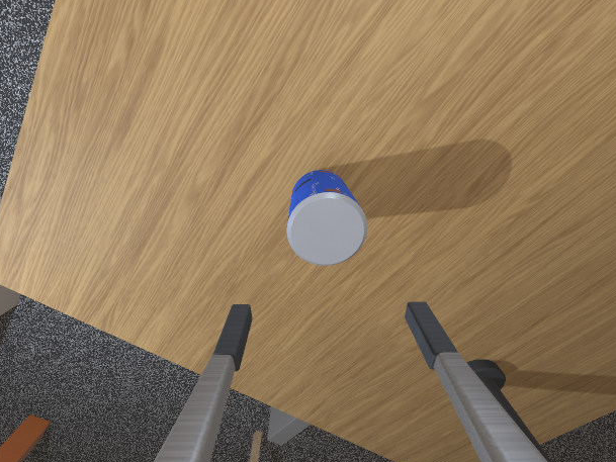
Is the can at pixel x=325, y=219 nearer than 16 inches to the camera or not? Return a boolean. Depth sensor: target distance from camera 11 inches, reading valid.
true
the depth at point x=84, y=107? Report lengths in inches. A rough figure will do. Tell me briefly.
The range from the camera to point x=84, y=107 is 14 inches.
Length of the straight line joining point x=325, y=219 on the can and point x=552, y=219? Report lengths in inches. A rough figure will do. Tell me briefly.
The distance from point x=325, y=219 on the can to point x=552, y=219 is 18 inches.
